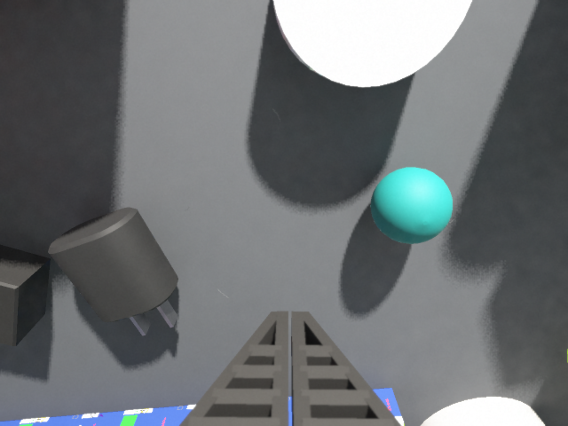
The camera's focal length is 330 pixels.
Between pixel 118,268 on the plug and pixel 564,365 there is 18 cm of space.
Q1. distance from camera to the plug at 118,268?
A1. ~9.3 cm

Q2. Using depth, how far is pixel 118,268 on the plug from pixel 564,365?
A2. 18 cm

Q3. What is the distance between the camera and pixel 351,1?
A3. ~6.7 cm

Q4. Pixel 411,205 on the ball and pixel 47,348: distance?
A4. ~14.7 cm

